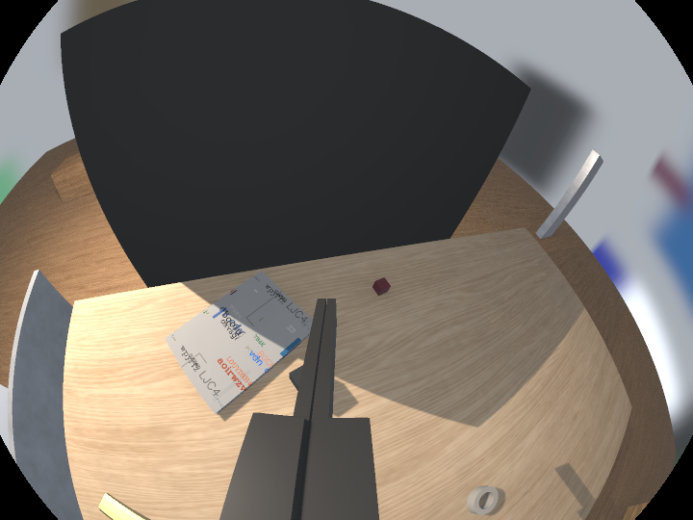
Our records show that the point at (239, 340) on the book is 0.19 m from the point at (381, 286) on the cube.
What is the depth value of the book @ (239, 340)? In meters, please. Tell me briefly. Depth: 0.238 m.
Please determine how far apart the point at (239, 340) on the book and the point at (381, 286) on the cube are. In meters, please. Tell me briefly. 0.19 m
